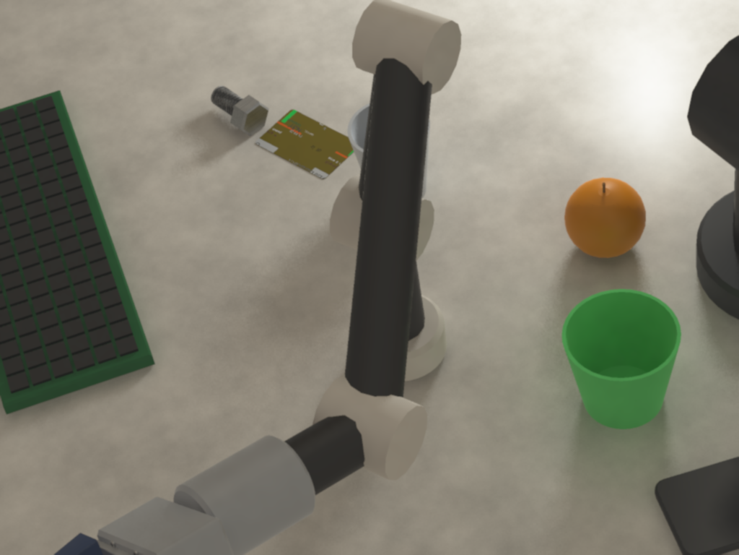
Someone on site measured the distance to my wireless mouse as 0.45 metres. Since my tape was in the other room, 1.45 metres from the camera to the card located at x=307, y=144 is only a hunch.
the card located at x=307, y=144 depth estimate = 1.78 metres
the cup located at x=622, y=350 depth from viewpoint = 1.55 metres
